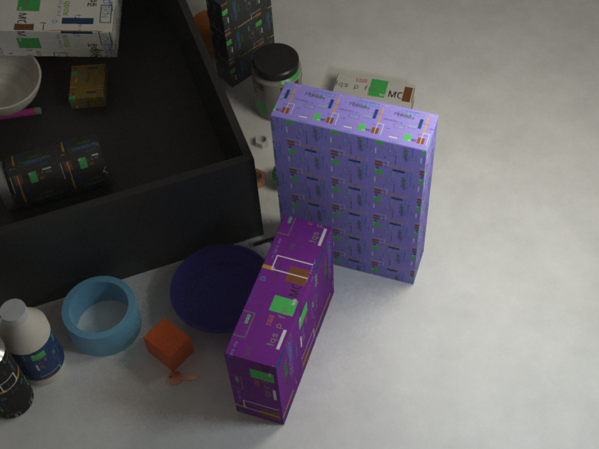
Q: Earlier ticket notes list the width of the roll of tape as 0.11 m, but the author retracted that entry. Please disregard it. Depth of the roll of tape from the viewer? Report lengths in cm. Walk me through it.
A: True size ~ 9.1 cm
Edge pixels: (68, 332), (135, 300)
Apparent size = sqrt((135 - 68)**2 + (332 - 300)**2) = 74 px
Focal length ~ 970 px
Distance = focal length * true size / apparent size = 970 * 9.1 / 74 = 119.3 cm
